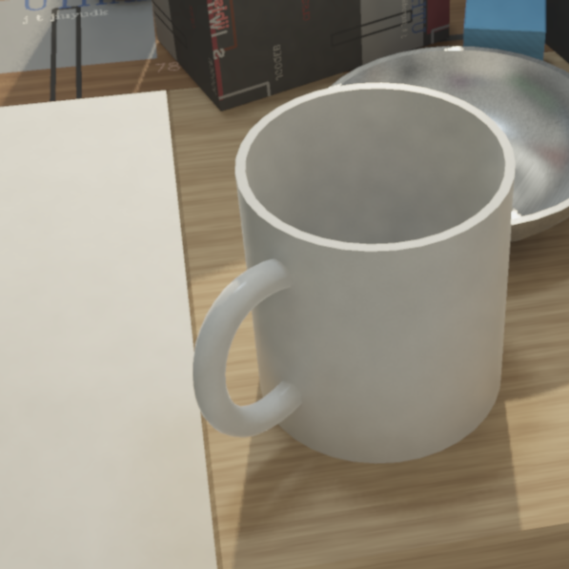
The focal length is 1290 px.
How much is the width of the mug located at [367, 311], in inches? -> 3.4 in
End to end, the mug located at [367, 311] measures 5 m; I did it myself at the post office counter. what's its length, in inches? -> 5 m can't be right. It looks like about 5 in.
